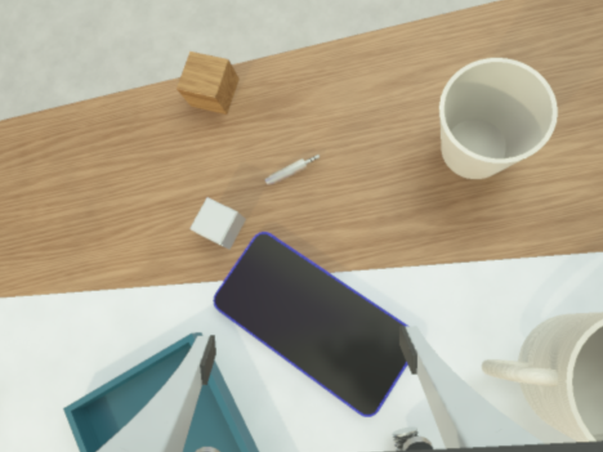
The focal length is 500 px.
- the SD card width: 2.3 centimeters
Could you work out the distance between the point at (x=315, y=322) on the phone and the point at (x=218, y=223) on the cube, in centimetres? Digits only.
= 11.1
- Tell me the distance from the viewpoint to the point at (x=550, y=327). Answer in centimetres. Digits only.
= 35
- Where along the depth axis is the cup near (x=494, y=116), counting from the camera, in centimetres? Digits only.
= 40.5
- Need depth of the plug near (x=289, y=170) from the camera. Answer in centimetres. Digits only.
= 42.6
